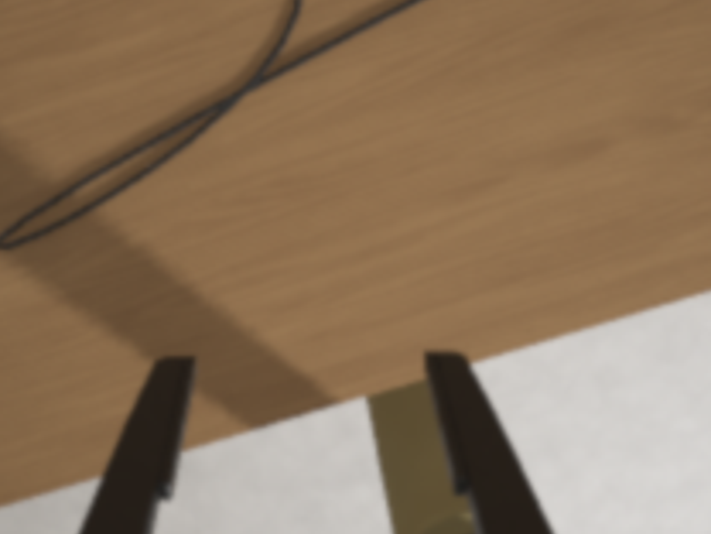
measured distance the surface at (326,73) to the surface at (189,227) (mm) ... 108
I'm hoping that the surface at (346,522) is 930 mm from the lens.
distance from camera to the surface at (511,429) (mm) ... 1303
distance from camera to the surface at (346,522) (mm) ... 1365
